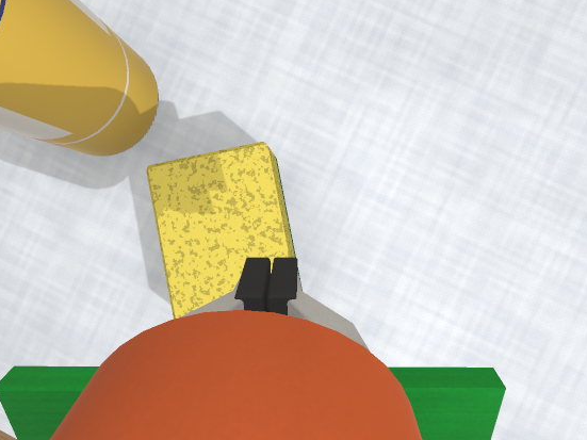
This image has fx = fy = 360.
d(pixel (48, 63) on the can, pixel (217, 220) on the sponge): 8.6 cm
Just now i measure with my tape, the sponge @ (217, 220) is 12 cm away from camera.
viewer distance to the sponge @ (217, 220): 12 cm
